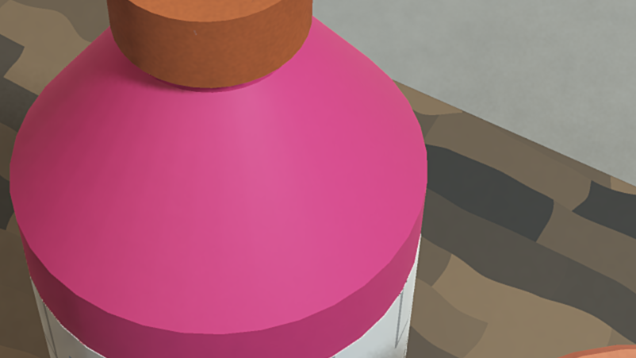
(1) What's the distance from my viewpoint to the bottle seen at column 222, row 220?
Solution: Approximately 8.2 in
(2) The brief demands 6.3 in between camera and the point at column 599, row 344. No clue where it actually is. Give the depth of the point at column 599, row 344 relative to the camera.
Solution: Approximately 13.3 in
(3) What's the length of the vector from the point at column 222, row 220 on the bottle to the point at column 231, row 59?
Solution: Approximately 1 in
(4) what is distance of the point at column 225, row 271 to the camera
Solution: Approximately 8.2 in
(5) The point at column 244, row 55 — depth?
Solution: Approximately 7.7 in
